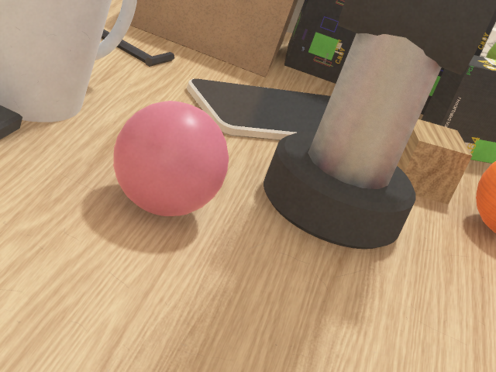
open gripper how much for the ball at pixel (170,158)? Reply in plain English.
The width across the ball at pixel (170,158) works out to 6.5 centimetres.

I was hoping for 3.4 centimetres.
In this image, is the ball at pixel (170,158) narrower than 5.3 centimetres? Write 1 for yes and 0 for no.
0

